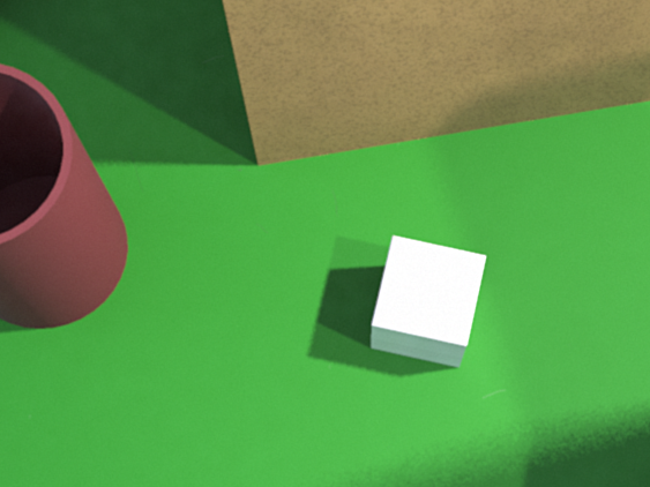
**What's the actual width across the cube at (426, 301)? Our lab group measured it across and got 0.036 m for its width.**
0.036 m

